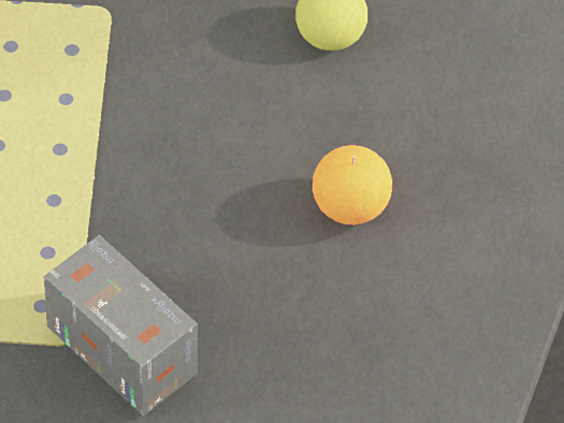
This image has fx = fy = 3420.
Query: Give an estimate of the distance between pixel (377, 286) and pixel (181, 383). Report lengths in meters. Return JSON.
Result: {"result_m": 0.19}
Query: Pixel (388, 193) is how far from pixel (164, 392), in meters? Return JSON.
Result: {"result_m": 0.26}
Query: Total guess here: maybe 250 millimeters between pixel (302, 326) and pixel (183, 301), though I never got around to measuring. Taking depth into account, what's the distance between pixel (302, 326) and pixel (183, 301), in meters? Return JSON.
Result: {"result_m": 0.1}
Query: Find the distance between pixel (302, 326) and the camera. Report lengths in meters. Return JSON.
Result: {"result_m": 2.82}
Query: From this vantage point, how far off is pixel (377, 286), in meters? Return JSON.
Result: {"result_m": 2.85}
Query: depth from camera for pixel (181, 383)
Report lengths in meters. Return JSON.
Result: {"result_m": 2.78}
